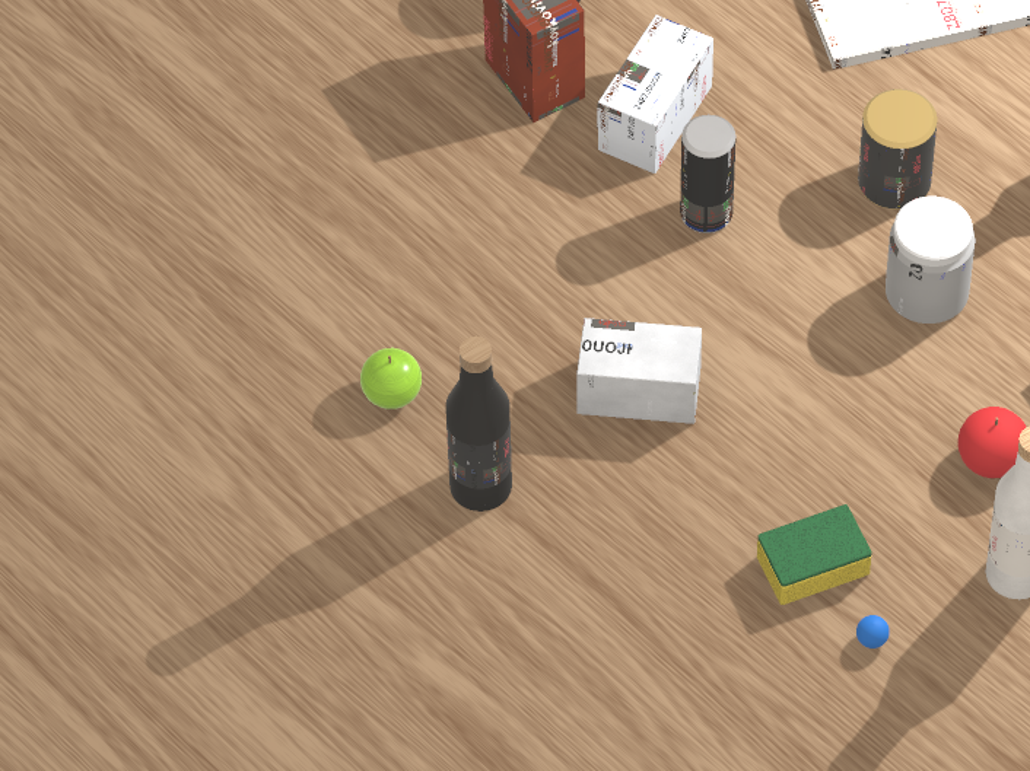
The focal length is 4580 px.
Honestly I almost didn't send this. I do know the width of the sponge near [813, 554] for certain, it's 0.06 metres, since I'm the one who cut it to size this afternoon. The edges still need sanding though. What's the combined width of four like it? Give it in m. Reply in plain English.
It works out to 0.24 metres.

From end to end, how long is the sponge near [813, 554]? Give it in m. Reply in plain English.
It's 0.08 metres long.

